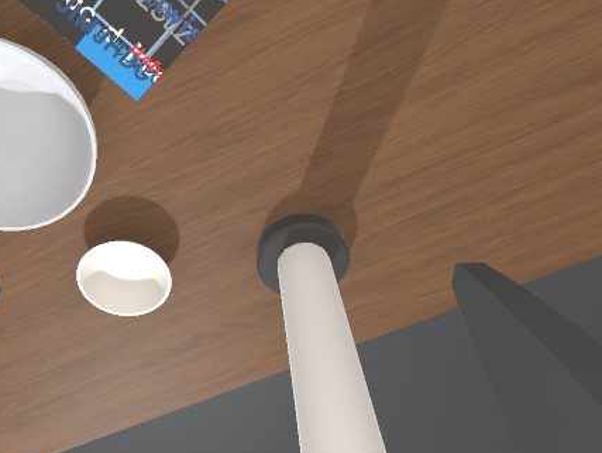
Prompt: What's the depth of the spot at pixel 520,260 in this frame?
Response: The spot at pixel 520,260 sits about 55.1 cm away.

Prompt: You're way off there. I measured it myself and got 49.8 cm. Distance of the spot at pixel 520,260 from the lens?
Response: The depth is 49.8 cm.

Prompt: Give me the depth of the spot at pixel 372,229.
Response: The camera is 46 cm from the spot at pixel 372,229.

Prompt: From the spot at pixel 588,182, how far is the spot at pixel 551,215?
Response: 3.8 cm

